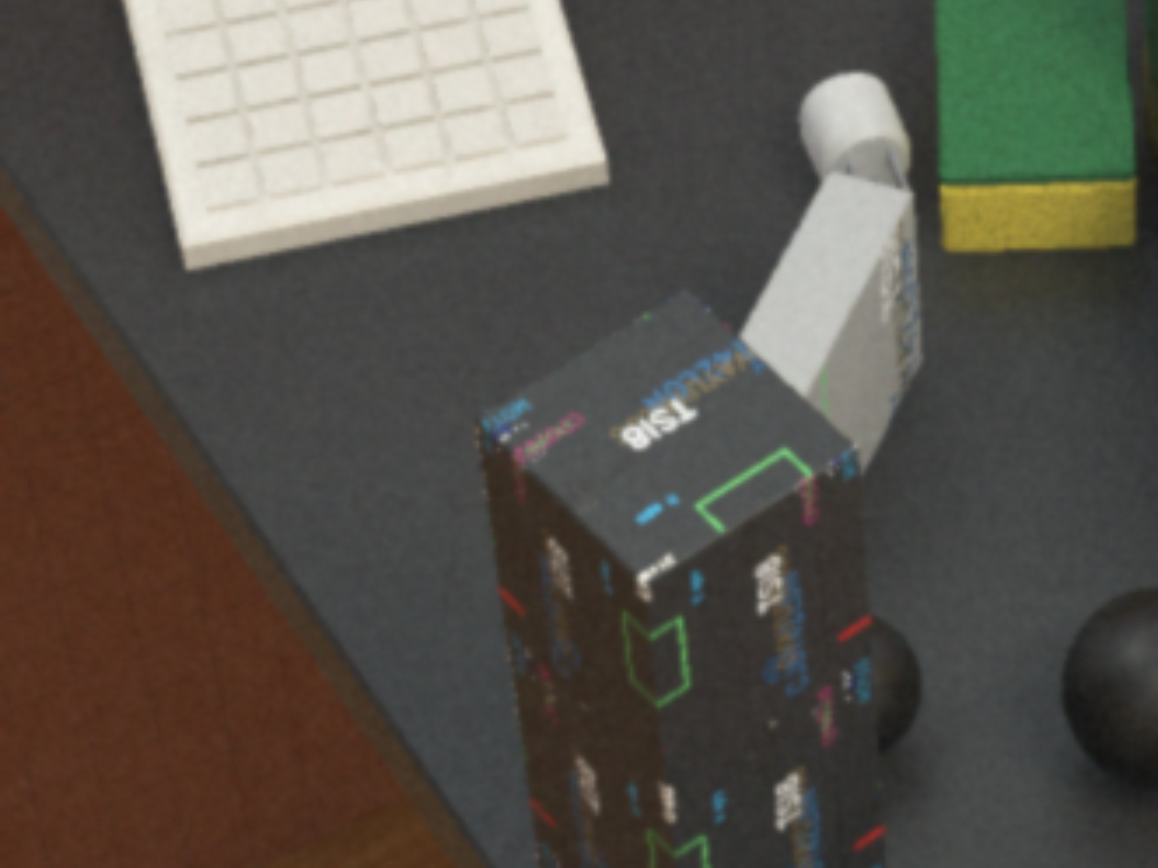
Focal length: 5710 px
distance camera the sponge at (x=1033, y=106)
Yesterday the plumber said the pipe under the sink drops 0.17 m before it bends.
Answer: 1.72 m
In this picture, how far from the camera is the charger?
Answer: 1.71 m
